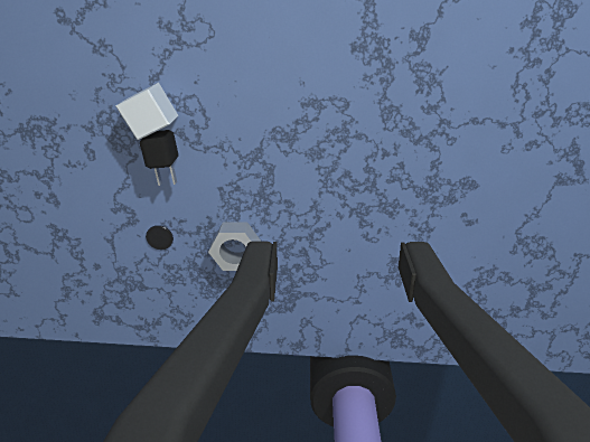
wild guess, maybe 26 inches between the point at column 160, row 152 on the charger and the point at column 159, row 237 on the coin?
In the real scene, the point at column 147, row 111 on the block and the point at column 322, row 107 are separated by 5 inches, point to point.
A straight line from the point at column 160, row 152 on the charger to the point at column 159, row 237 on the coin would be 4 inches long.
